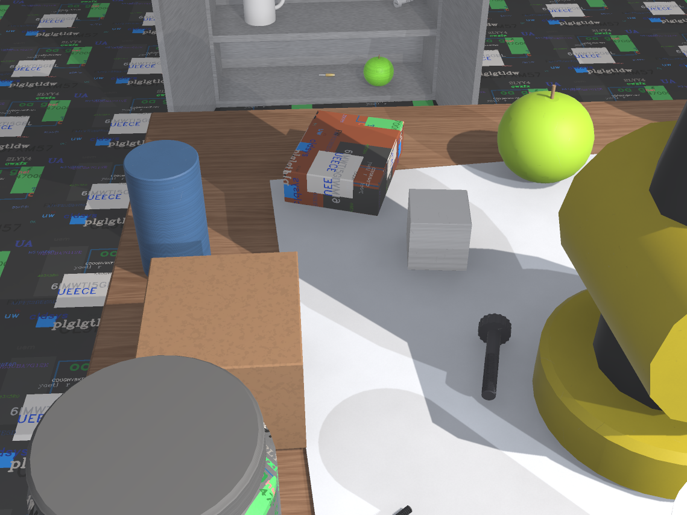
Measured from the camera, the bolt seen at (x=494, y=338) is 19.4 in away.
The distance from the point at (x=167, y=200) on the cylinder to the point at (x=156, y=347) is 4.8 in.
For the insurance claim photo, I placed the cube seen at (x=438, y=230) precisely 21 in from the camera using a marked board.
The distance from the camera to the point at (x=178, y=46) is 70.7 in.
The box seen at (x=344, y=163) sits 23.8 in from the camera.
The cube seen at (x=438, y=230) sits 21 in from the camera.
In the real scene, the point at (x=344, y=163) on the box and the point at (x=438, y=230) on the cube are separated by 4.1 in, point to point.
